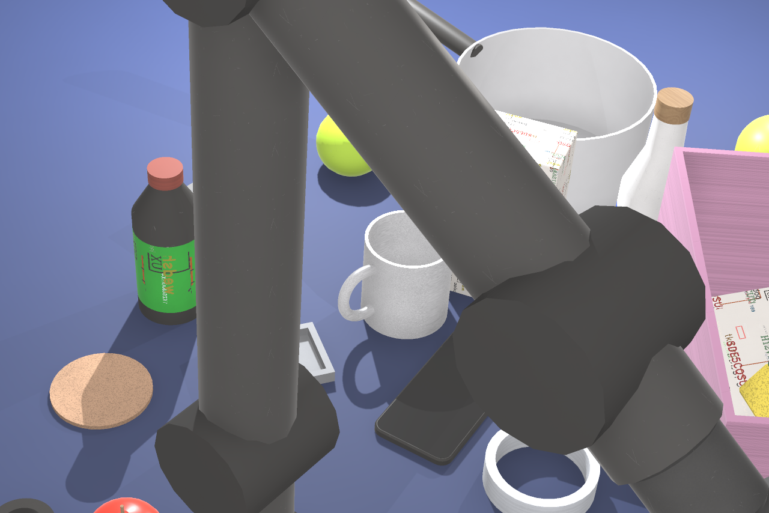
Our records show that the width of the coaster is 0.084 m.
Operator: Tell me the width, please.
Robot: 0.084 m.
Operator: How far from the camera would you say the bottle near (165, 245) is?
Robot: 1.176 m.
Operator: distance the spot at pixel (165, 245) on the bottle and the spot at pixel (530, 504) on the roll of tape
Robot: 0.369 m.
